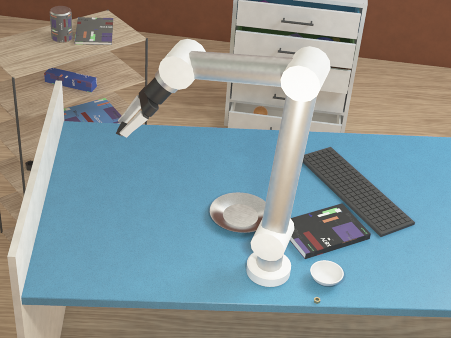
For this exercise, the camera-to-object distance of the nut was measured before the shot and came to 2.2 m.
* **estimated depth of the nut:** 2.2 m
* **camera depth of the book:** 2.4 m
